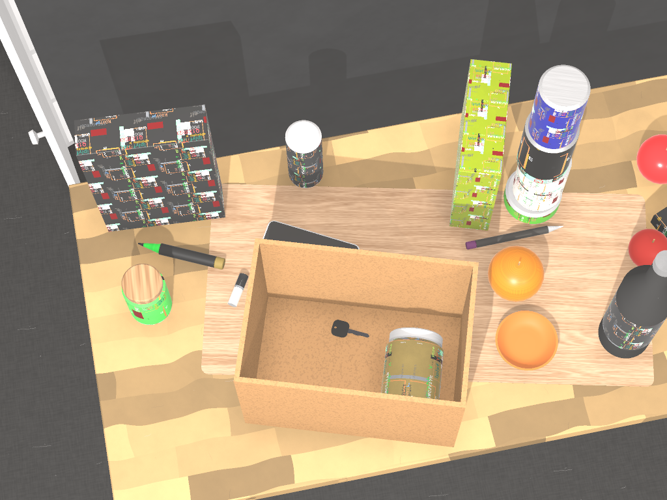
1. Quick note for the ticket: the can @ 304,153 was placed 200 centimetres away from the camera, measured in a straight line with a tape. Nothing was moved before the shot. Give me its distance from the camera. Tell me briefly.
It's 200 centimetres away.
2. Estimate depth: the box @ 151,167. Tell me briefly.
Depth: 191 centimetres.
